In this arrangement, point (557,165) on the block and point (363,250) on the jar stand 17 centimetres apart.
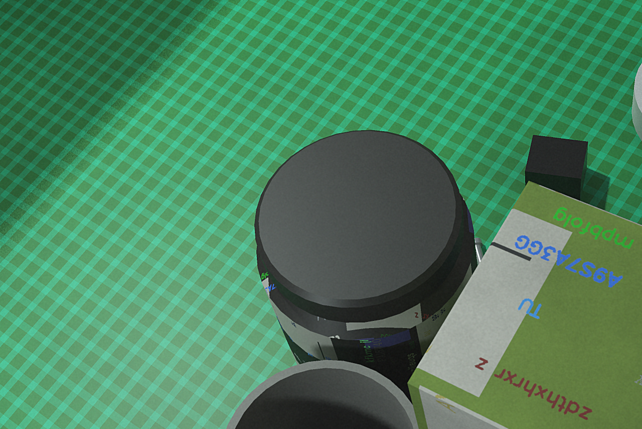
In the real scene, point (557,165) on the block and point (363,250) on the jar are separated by 17 centimetres, point to point.
